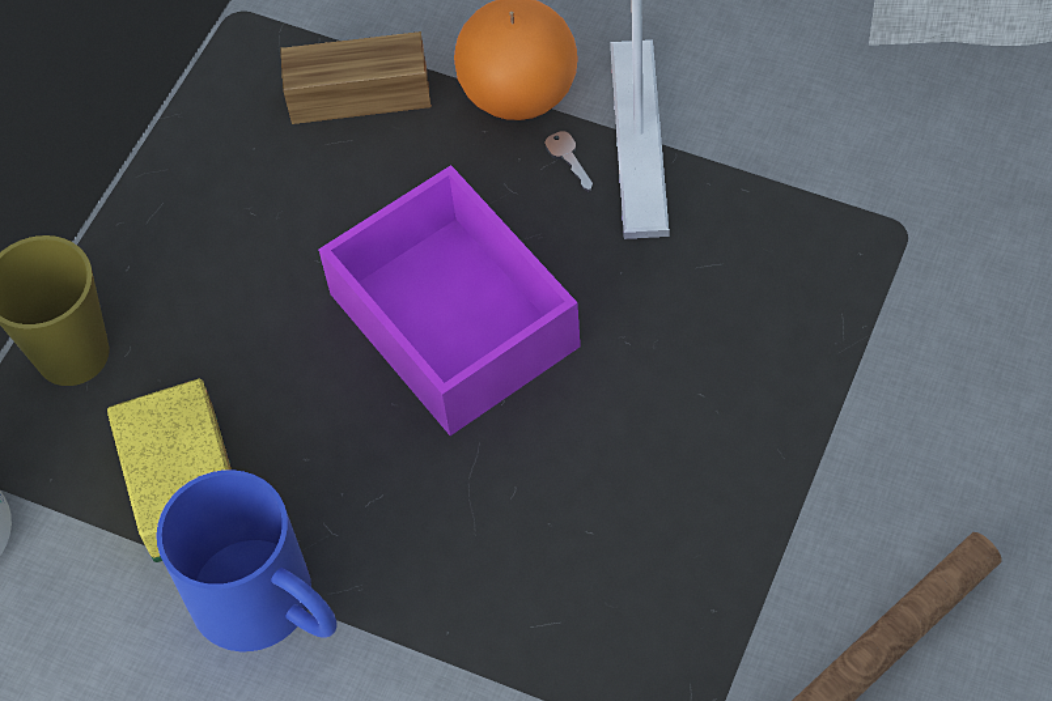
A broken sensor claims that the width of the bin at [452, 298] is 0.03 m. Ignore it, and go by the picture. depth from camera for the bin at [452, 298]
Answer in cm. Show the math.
Actual size ≈ 14.7 cm
Edge pixels: (379, 210), (525, 383)
Size in pixels = √((525 - 379)² + (383 - 210)²) = 226 px
Focal length ≈ 2030 px
Distance from the camera = focal length × actual size / size in pixels = 2030 × 14.7 / 226 = 132.0 cm
